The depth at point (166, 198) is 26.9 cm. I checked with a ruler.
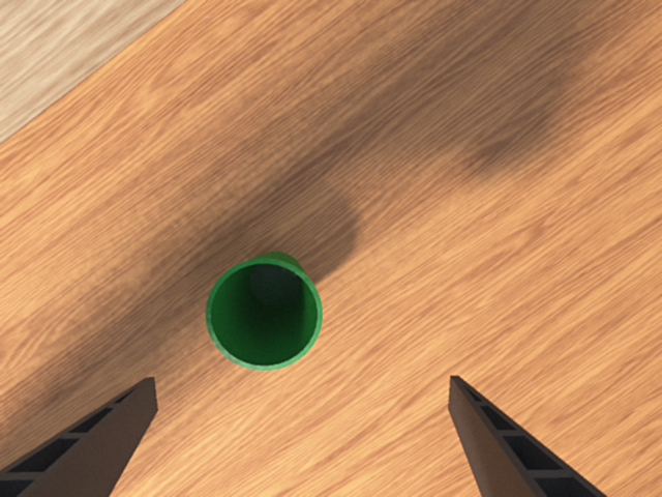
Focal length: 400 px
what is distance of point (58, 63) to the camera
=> approximately 75.3 cm
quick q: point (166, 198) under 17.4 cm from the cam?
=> no
